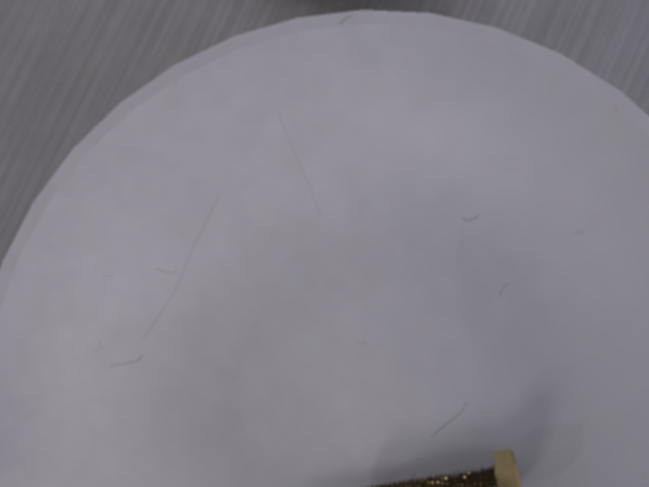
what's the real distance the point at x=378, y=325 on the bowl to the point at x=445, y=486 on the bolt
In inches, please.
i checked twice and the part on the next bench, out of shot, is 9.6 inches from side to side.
approximately 1.5 inches
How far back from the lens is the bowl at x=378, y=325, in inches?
approximately 8.2 inches
